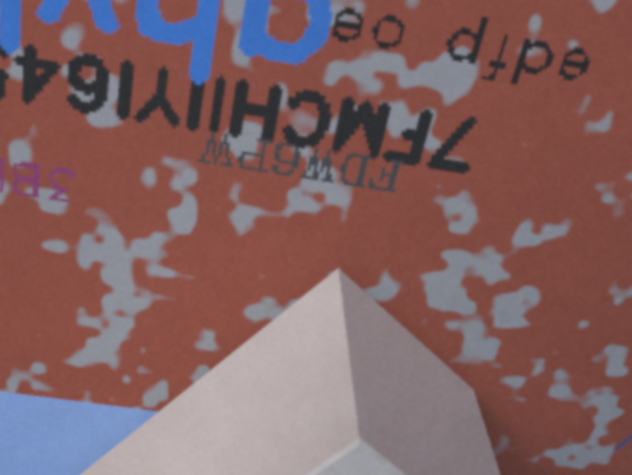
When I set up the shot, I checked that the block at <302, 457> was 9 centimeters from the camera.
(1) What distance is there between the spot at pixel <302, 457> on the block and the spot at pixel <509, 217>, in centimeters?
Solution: 4.3
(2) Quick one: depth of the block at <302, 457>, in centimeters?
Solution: 9
